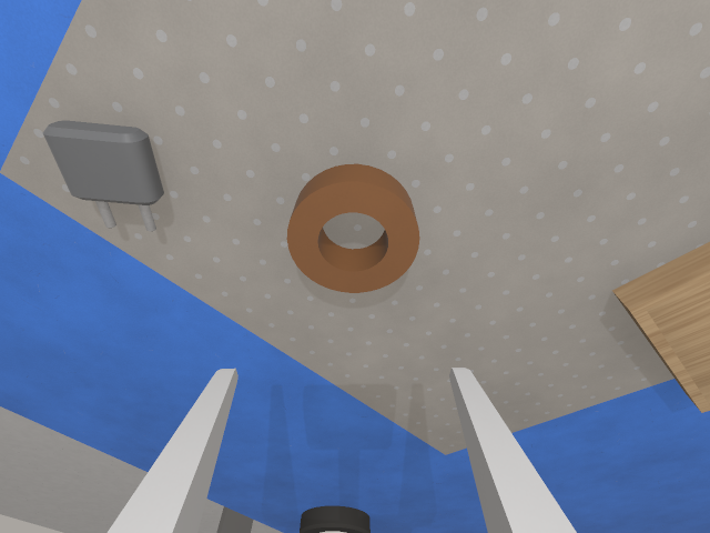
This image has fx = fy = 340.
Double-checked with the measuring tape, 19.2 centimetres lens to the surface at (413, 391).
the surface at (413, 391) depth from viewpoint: 19.2 centimetres.
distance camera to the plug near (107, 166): 10.2 centimetres.
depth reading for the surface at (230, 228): 12.7 centimetres.
